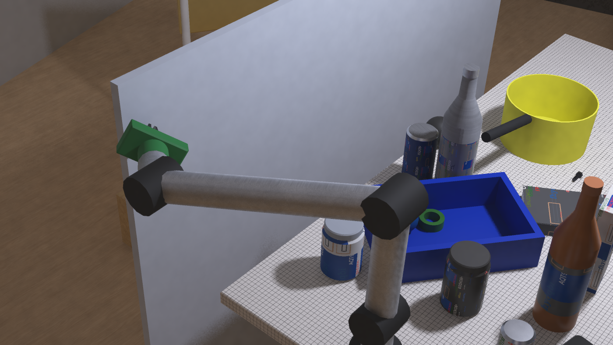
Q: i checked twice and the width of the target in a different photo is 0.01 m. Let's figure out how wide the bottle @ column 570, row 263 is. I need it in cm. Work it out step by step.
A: Depth: about 137.4 cm
Edges: (550, 247), (595, 260)
Size in pixels = sqrt((595 - 550)^2 + (260 - 247)^2) = 47 px
Focal length: about 840 px
True size = depth * size in pixels / focal length = 137.4 * 47 / 840 = 7.7 cm
